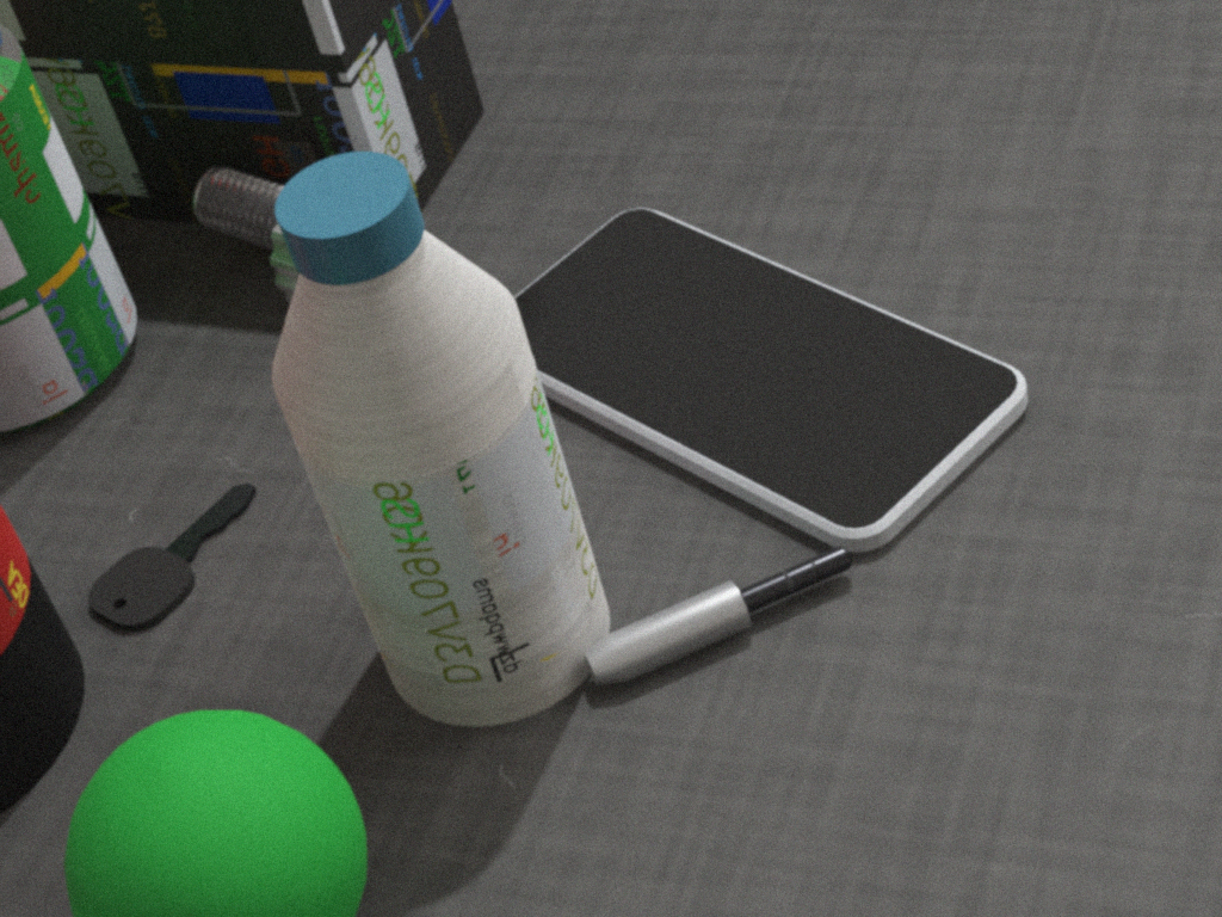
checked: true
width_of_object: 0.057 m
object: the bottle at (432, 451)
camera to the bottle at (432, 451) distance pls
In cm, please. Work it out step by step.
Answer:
True size = 5.7 cm (as stated)
Edge pixels: (309, 476), (545, 398)
Size in the image = sqrt((545 - 309)^2 + (476 - 398)^2) = 249 px
Focal length ≈ 2400 px
Distance = focal length * true size / size in the image = 2400 * 5.7 / 249 = 54.9 cm
